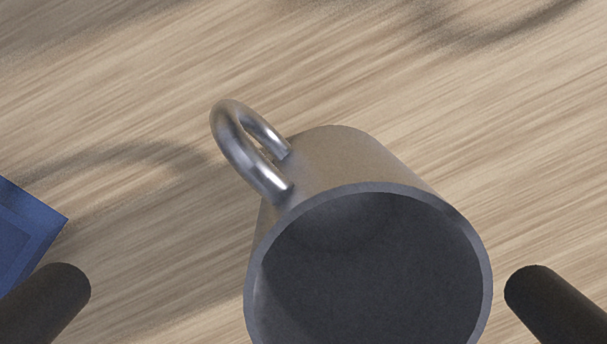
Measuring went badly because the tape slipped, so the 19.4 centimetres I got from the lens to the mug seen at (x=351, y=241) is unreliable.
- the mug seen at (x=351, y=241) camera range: 23.1 centimetres.
